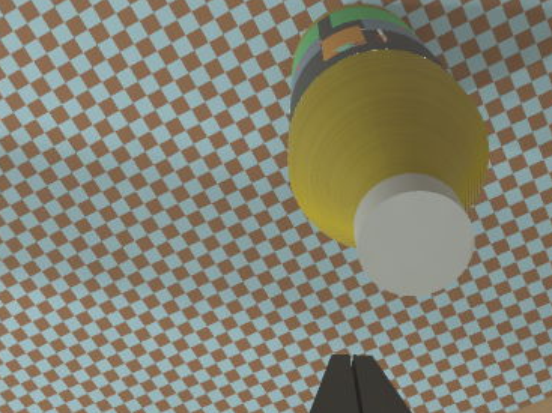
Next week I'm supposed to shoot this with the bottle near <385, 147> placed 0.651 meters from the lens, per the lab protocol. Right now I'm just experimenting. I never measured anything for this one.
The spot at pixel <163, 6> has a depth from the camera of 0.38 meters.
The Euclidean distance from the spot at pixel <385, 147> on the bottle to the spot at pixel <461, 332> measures 0.27 meters.
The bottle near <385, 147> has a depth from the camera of 0.21 meters.
